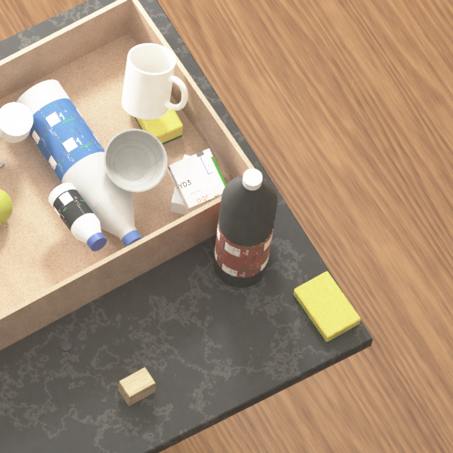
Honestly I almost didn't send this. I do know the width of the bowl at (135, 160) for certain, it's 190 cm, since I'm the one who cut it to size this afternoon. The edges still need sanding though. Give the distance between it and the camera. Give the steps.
190 cm can't be right, so I'll go by the picture.
True span ~ 10.2 cm
Endpoints: (104, 160), (167, 160)
Span in the image = 167 - 104 = 63 px
Focal length ~ 3260 px
Distance from the camera = focal length * true span / span in the image = 3260 * 10.2 / 63 = 527.8 cm
